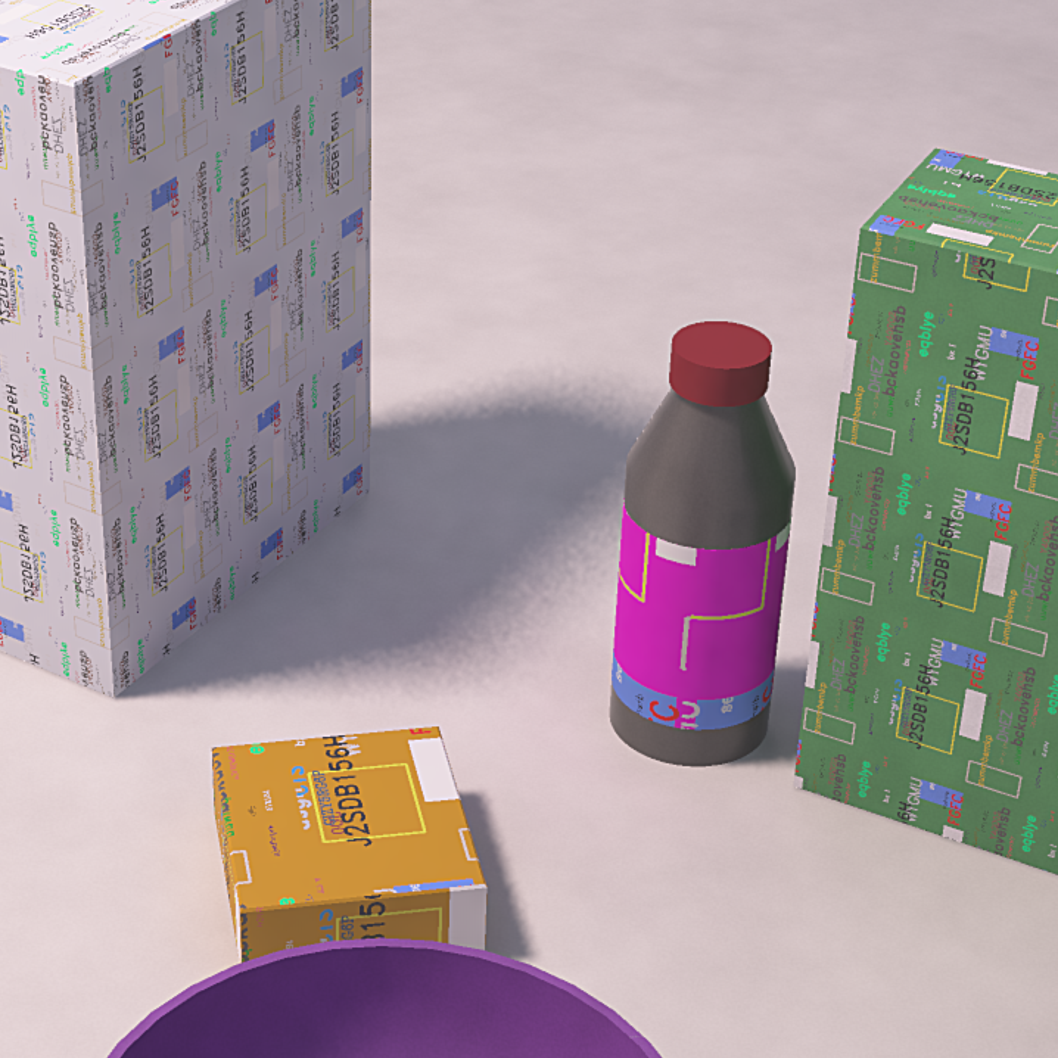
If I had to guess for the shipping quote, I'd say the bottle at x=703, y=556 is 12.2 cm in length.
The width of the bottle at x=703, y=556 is 5.2 cm.
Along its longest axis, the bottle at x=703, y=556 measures 14.6 cm.
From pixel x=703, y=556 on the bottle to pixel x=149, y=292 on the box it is 19 cm.
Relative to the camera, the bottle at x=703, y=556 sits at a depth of 76.4 cm.
